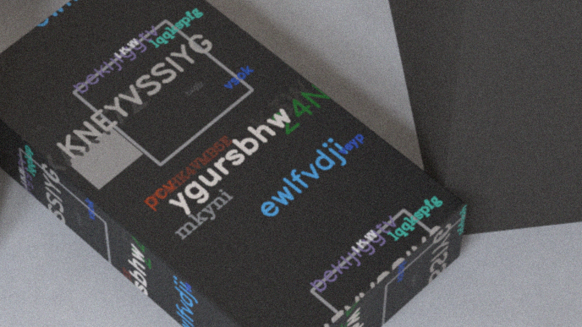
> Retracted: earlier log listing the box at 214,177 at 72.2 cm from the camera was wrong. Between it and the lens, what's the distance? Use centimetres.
81.1
